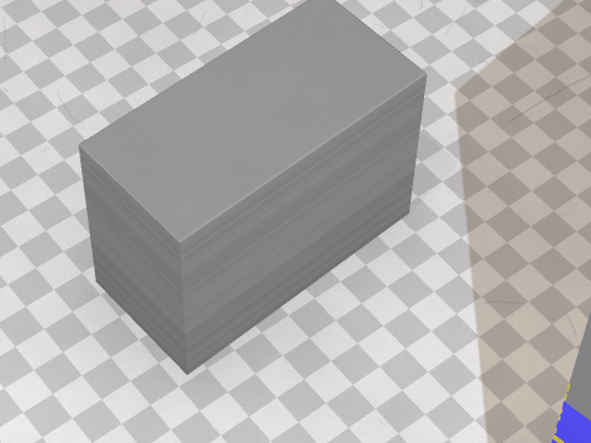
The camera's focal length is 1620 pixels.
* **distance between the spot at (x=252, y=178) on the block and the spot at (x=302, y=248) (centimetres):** 4
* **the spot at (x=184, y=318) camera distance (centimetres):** 42
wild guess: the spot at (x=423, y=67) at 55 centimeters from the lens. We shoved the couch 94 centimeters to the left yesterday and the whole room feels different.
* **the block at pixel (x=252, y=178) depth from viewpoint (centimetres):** 40
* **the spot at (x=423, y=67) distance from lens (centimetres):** 51
